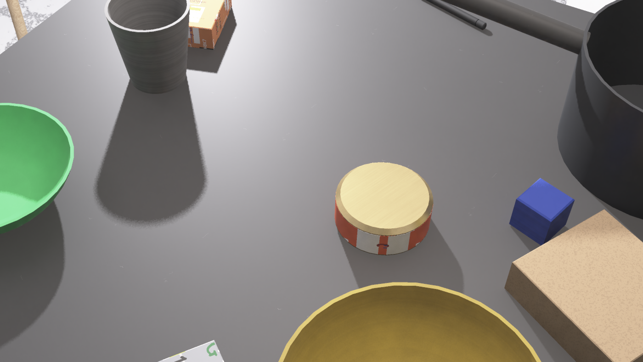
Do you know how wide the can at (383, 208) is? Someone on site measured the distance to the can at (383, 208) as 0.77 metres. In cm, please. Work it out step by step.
Distance from the camera = 77.0 cm (your figure)
Opposite edges: (335, 205), (431, 211)
Apparent size = sqrt((431 - 335)^2 + (211 - 205)^2) = 96 px
Focal length: about 830 px
Physical size = distance from the camera * apparent size / focal length = 77.0 * 96 / 830 = 8.9 cm
